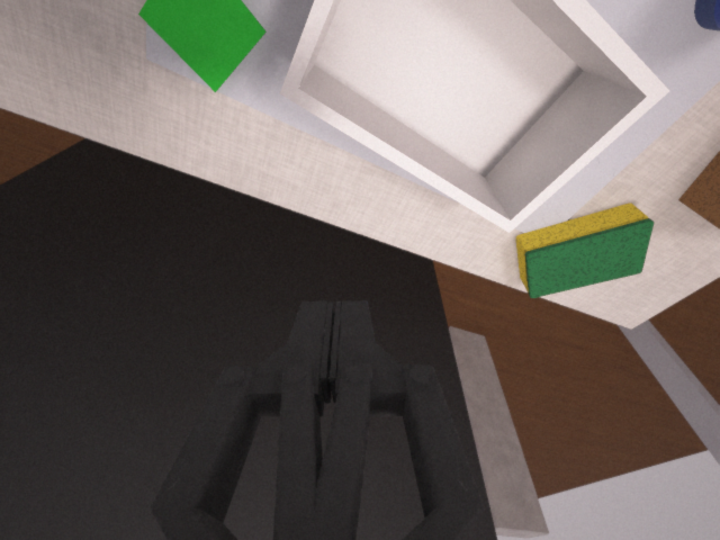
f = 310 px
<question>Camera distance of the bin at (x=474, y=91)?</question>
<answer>Depth: 8.7in.</answer>
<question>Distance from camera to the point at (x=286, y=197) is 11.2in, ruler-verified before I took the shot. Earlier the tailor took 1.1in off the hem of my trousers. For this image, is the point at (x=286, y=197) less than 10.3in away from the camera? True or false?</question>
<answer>False</answer>
